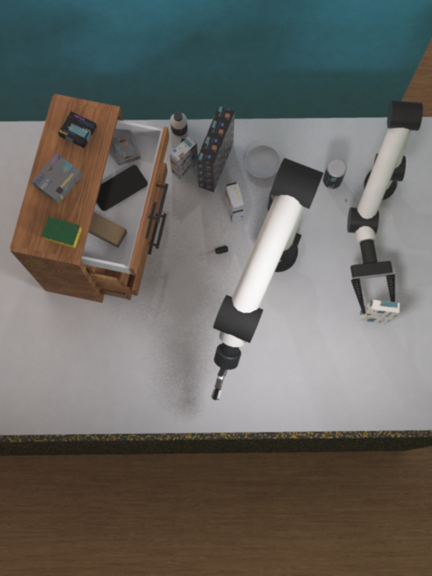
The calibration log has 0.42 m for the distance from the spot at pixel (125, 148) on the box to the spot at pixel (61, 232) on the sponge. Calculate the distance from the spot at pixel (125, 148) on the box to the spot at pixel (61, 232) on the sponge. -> 0.42 m
